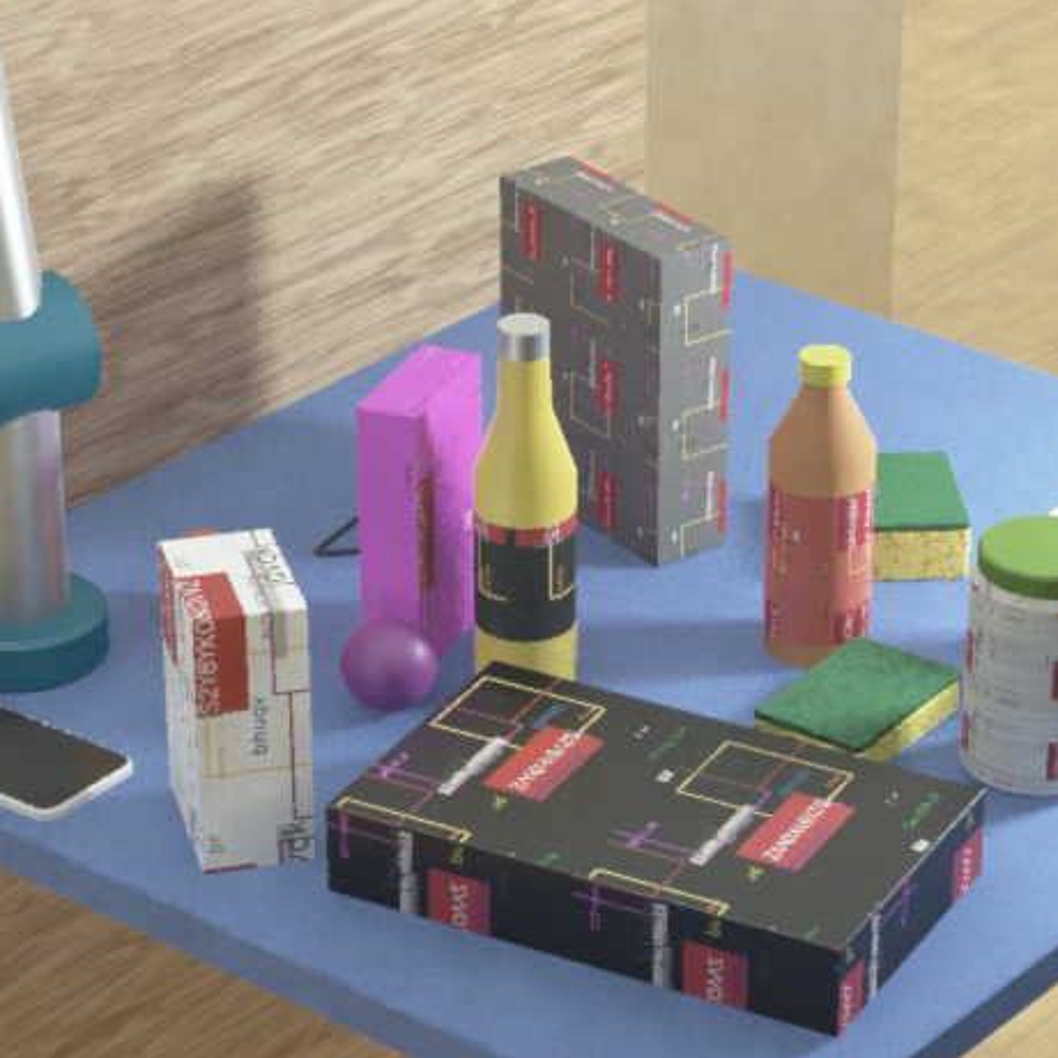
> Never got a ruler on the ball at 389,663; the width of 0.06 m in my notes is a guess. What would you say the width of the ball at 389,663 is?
0.05 m wide.
